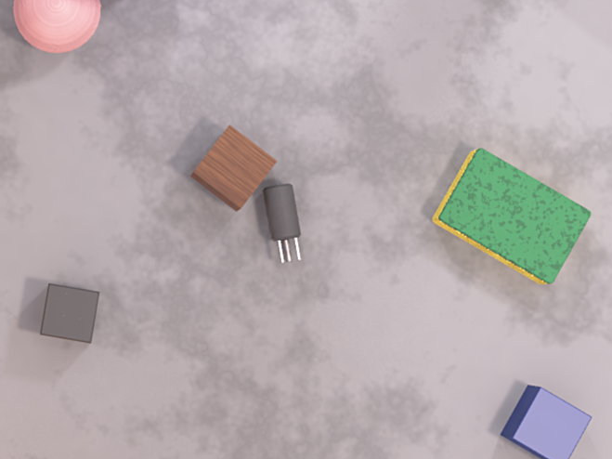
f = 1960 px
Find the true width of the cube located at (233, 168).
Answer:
Somewhere near 0.04 m.
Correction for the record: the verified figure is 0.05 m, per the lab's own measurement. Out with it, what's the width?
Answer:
Using the given value, 0.05 m.
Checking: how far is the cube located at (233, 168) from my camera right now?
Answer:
The camera is 1.68 m from the cube located at (233, 168).
